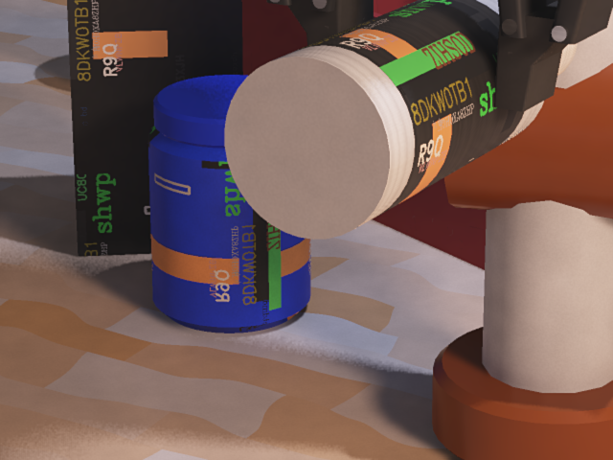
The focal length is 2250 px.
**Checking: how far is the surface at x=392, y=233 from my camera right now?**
Close to 49.8 inches.

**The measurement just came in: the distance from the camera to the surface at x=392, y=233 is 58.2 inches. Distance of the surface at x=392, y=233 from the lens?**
Depth: 58.2 inches.

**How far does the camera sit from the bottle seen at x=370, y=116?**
Depth: 27 inches.

